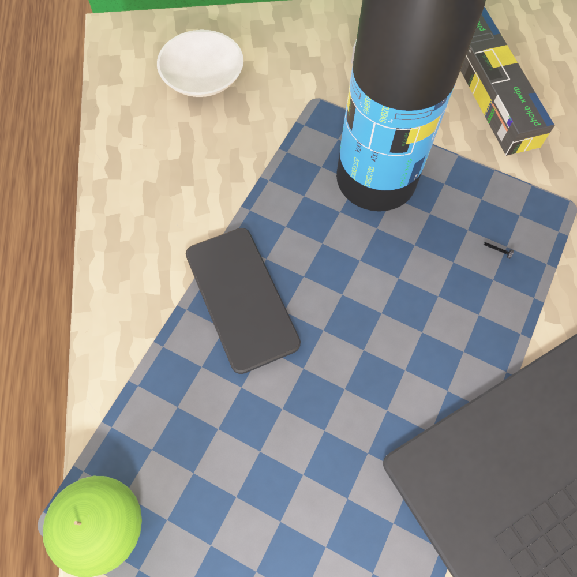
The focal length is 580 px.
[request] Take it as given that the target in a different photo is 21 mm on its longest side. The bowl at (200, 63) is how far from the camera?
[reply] roughly 691 mm
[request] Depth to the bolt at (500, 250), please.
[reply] roughly 590 mm
